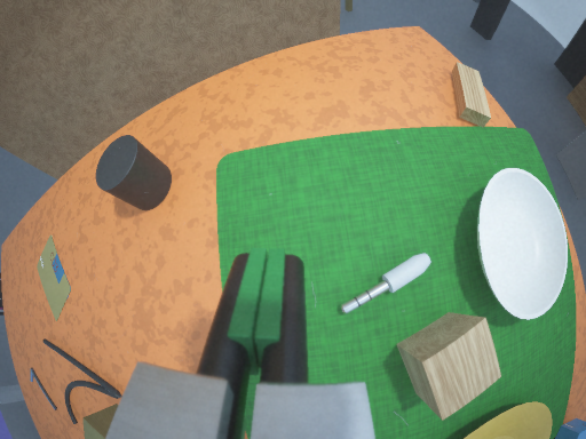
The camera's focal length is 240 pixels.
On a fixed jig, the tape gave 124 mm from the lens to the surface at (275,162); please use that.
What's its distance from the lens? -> That's 124 mm.
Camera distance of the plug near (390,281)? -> The depth is 93 mm.
